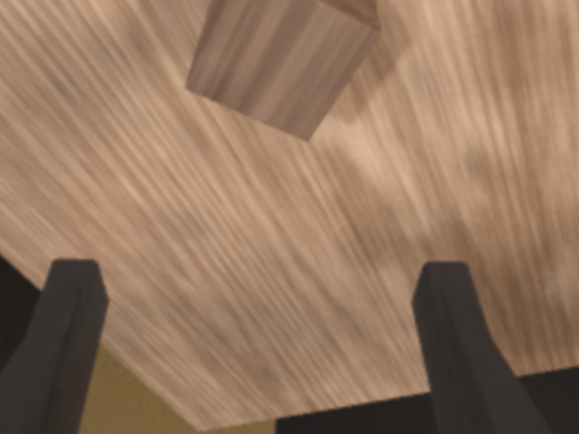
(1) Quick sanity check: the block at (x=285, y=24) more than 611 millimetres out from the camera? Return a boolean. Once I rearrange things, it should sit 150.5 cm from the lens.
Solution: False
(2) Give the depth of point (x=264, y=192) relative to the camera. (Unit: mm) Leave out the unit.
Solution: 315
